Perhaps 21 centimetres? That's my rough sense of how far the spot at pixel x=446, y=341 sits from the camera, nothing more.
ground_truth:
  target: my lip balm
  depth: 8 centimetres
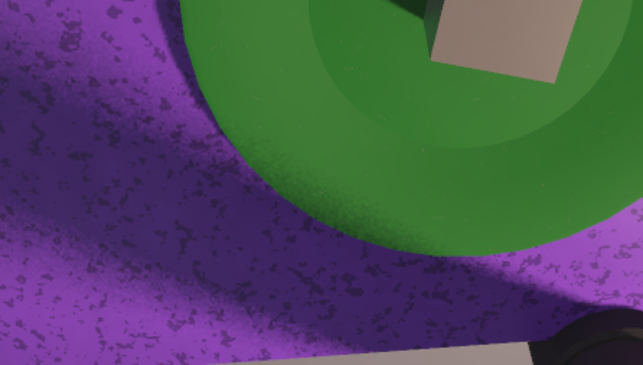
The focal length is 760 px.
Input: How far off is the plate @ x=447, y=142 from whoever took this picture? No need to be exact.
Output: approx. 38 centimetres
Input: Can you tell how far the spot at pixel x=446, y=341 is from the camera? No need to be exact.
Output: approx. 45 centimetres
